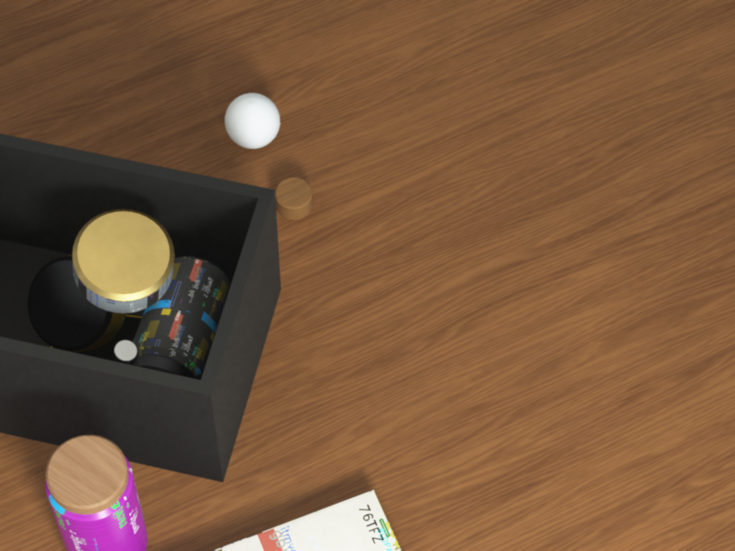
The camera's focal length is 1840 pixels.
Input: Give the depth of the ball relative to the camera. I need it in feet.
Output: The camera sees the ball at a depth of 5.7 feet.
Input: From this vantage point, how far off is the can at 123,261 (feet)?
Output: The distance between the lens and the can at 123,261 is 5.1 feet.
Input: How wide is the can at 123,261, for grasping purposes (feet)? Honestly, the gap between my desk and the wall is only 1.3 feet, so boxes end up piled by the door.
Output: The physical width of the can at 123,261 comes out to 0.3 feet.
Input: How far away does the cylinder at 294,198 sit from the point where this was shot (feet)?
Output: The depth of the cylinder at 294,198 is 5.7 feet.
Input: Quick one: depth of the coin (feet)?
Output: The coin has a depth from the camera of 5 feet.
